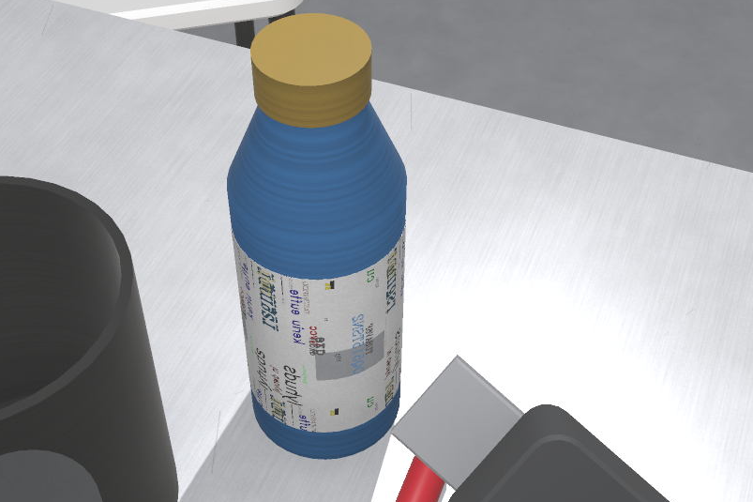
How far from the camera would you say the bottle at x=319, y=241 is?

30.1 centimetres.

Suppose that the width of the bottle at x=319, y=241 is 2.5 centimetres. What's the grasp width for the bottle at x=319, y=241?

2.5 centimetres.

